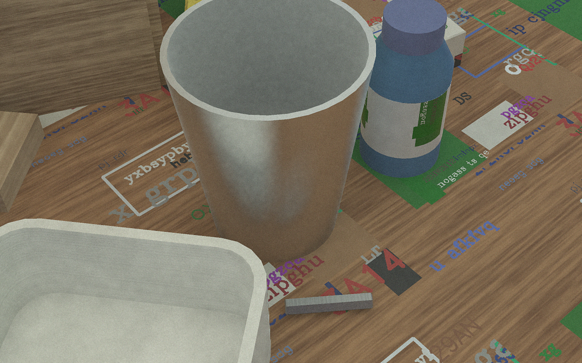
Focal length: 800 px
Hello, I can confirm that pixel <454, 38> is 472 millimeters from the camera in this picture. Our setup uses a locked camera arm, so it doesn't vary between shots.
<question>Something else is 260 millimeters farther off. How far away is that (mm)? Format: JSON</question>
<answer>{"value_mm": 732}</answer>
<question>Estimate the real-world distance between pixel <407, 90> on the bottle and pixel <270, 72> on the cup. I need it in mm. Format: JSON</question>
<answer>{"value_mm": 67}</answer>
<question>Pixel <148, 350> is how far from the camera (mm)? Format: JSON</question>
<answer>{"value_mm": 359}</answer>
